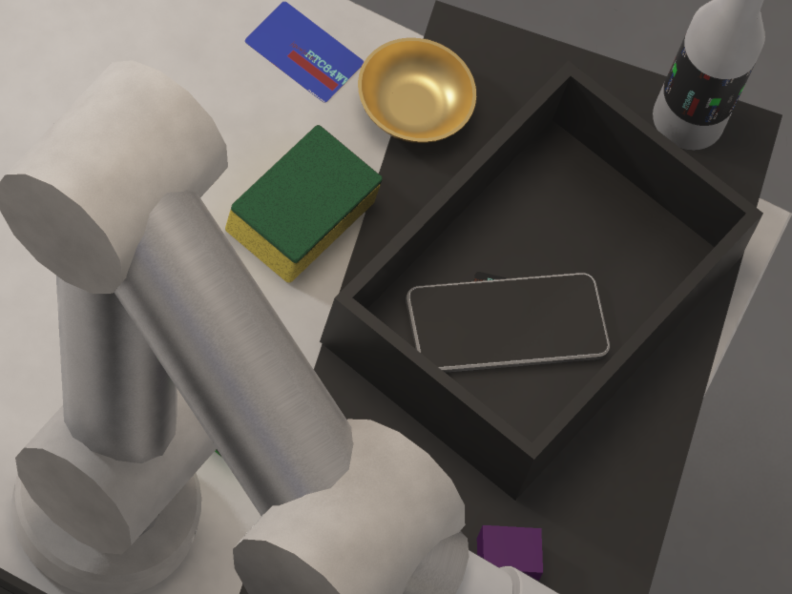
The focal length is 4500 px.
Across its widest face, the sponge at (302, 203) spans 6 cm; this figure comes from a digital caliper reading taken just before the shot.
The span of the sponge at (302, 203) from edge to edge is 6 cm.
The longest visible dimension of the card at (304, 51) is 7 cm.
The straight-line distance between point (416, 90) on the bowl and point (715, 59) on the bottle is 20 cm.
